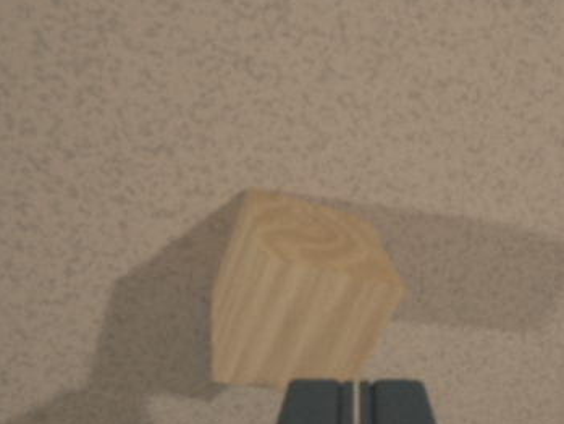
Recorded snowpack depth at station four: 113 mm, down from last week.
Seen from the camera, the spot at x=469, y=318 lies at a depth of 142 mm.
